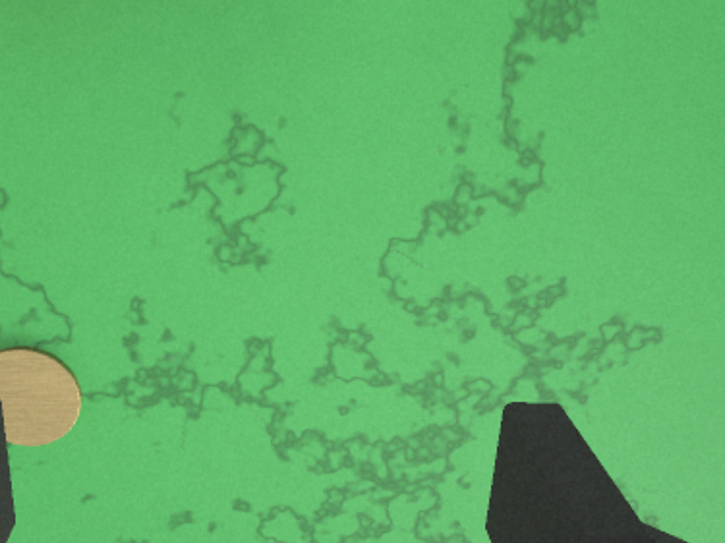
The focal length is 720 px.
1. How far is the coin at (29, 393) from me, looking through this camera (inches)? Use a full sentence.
The camera sees the coin at (29, 393) at a depth of 5.7 inches.
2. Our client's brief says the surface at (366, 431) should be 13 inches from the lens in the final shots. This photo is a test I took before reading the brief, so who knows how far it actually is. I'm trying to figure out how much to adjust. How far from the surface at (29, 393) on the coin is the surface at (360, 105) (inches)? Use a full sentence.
The 3D distance between the surface at (29, 393) on the coin and the surface at (360, 105) comes to 3.5 inches.
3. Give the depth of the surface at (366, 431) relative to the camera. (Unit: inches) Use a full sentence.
In camera coordinates, the surface at (366, 431) has a depth of 6.3 inches.
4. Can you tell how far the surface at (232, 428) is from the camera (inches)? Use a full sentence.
The scene depth at the surface at (232, 428) is 6.1 inches.
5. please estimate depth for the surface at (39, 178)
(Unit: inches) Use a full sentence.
The camera is separated from the surface at (39, 178) by 5.1 inches.
